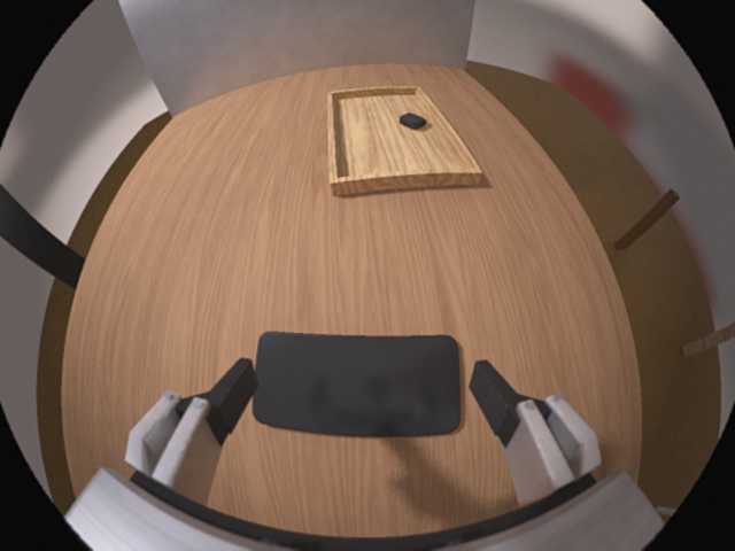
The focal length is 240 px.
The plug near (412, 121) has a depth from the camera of 283 millimetres.
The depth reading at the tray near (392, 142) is 279 millimetres.
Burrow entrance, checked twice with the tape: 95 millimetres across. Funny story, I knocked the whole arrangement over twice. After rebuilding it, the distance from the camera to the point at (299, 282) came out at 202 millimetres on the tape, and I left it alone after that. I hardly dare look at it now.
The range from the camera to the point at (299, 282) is 202 millimetres.
